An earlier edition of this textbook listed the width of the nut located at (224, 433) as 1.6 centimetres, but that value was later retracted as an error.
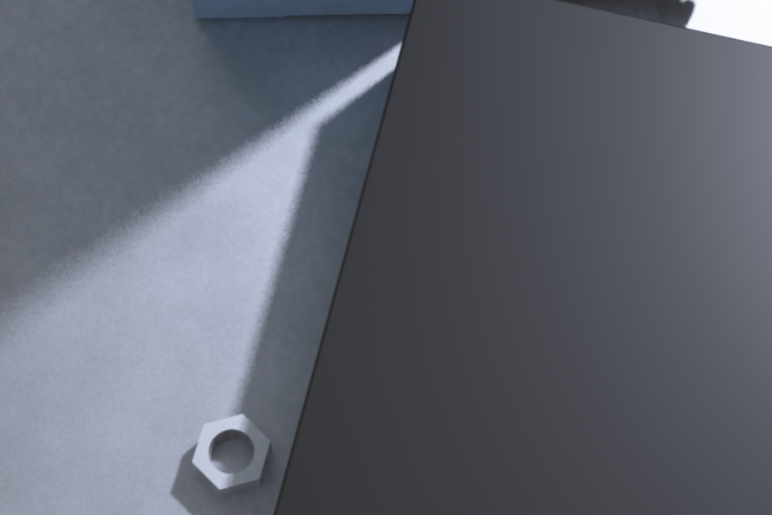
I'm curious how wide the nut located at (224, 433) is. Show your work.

Depth ≈ 46.6 cm
Opposite edges: (194, 466), (271, 445)
Apparent size = sqrt((271 - 194)^2 + (466 - 445)^2) = 80 px
Focal length ≈ 2030 px
Physical size = depth * apparent size / focal length = 46.6 * 80 / 2030 = 1.8 cm
